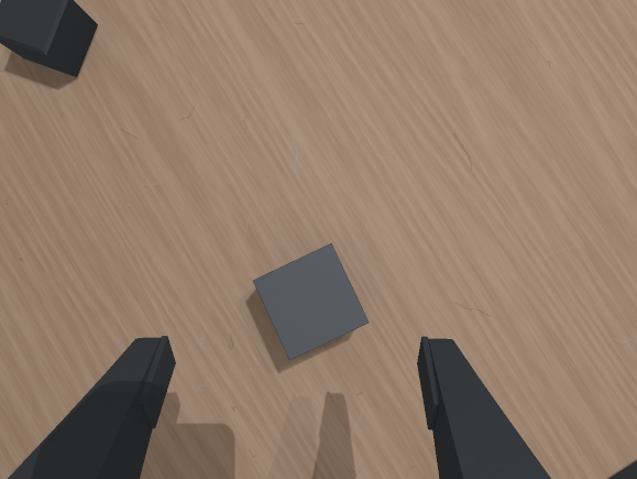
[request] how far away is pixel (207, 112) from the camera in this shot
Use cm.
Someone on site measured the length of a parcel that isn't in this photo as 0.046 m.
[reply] 26 cm
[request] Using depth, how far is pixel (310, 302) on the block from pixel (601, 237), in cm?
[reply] 15.6 cm
